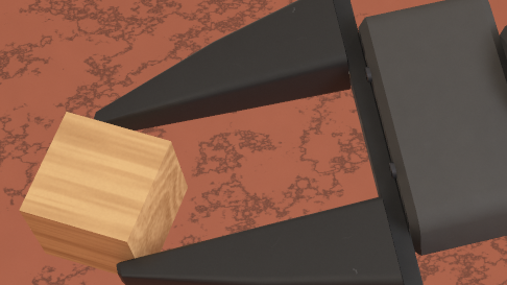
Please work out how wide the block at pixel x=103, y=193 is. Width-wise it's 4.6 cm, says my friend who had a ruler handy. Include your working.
Actual size = 4.6 cm (given)
Answer: 4.6 cm
